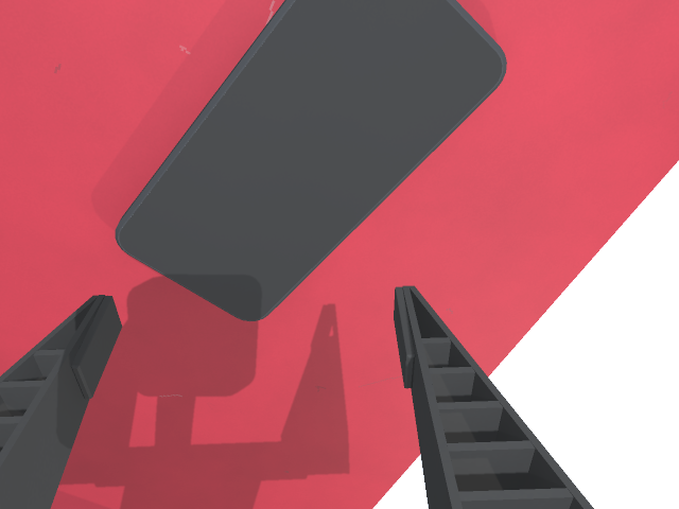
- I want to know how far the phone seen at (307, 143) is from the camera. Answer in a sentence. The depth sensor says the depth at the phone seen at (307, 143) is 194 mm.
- The phone seen at (307, 143) has a depth from the camera of 194 mm.
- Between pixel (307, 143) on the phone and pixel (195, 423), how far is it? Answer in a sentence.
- Going straight from pixel (307, 143) on the phone to pixel (195, 423) covers 163 mm.
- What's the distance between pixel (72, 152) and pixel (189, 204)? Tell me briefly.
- The straight-line distance between pixel (72, 152) and pixel (189, 204) is 44 mm.
